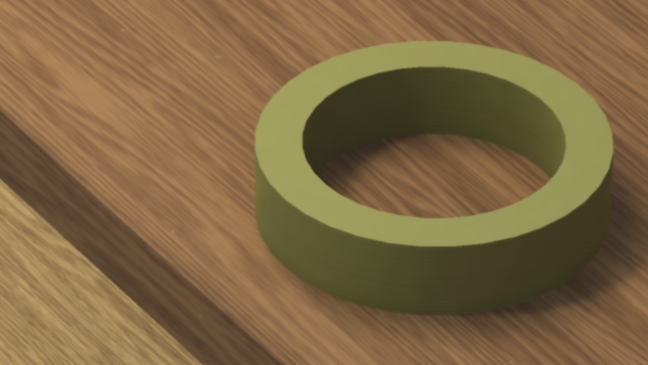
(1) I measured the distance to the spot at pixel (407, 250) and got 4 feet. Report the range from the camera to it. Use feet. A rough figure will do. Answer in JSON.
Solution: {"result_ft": 4}
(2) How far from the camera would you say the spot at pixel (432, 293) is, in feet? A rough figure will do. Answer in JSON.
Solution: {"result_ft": 4}
